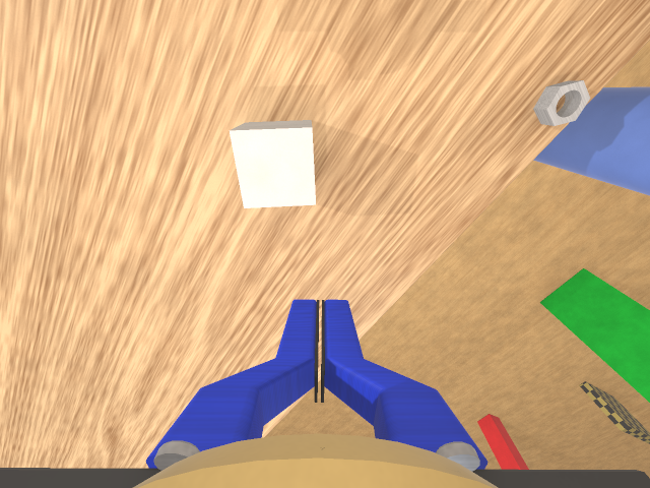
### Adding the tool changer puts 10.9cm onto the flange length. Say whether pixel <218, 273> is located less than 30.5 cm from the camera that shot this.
yes

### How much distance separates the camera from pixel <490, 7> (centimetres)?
The z-distance from the camera to pixel <490, 7> is 17.2 cm.

